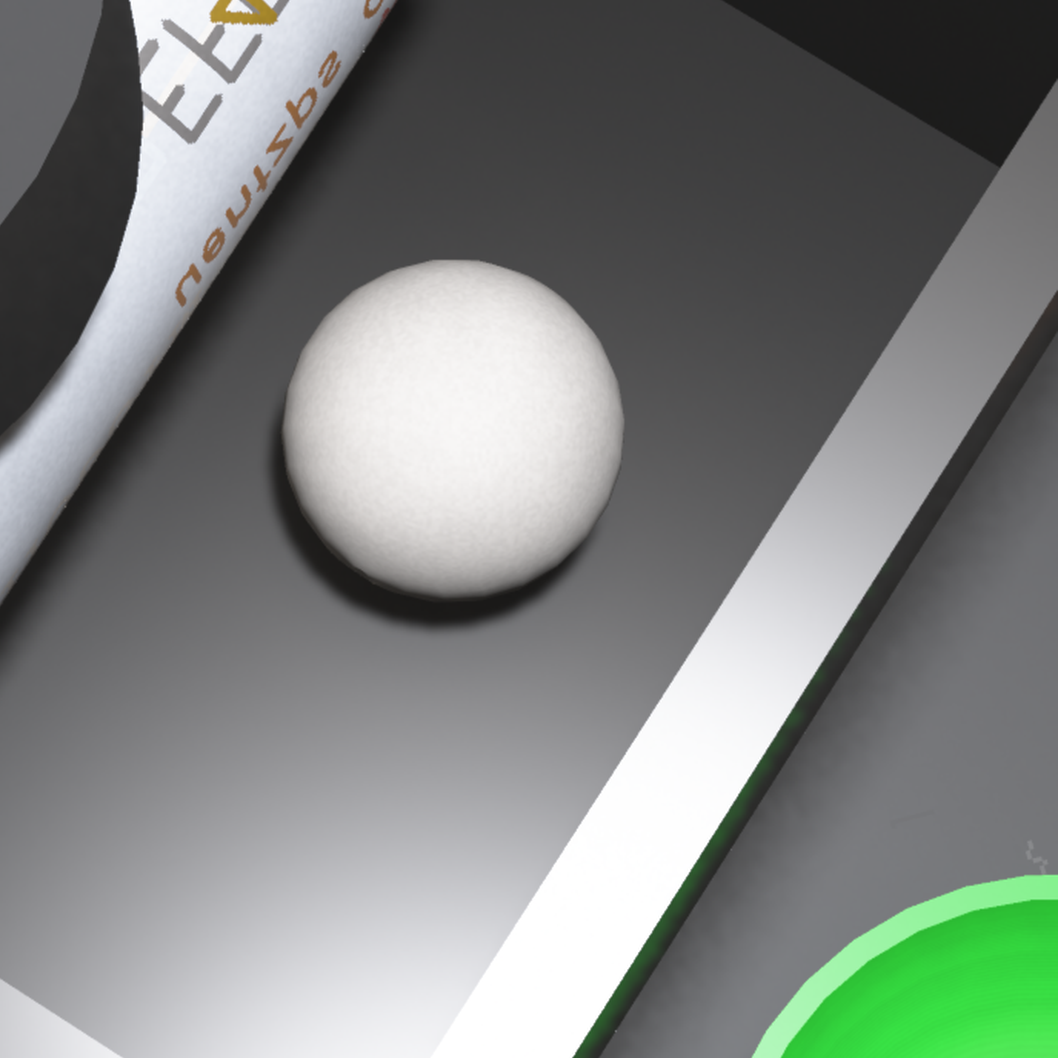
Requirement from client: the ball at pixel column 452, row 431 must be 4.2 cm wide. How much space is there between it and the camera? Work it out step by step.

Physical size ≈ 4.2 cm
Edge pixels: (282, 431), (623, 431)
Apparent size = 623 − 282 = 341 px
Focal length ≈ 4640 px
Depth = focal length × physical size / apparent size = 4640 × 4.2 / 341 = 57.1 cm
